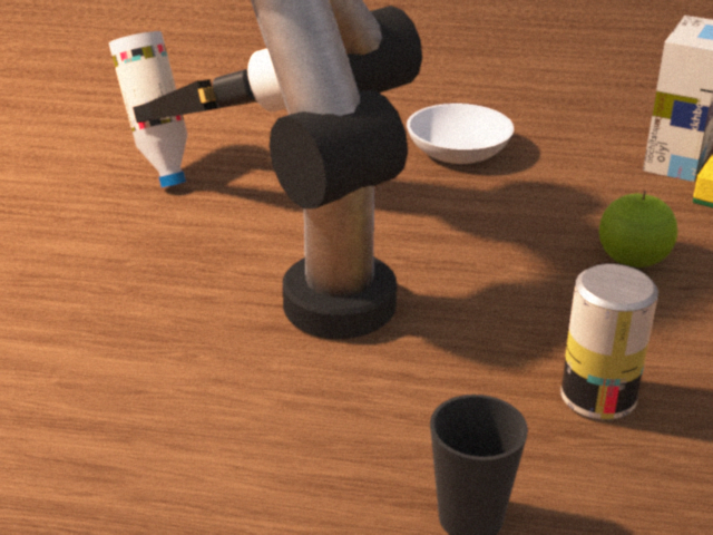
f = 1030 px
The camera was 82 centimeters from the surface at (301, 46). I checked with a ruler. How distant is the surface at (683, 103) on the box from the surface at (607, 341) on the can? About 44.7 centimeters.
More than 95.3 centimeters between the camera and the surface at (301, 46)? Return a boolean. False
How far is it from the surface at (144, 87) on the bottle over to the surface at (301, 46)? About 32.6 centimeters.
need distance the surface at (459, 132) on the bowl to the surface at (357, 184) About 43.3 centimeters.
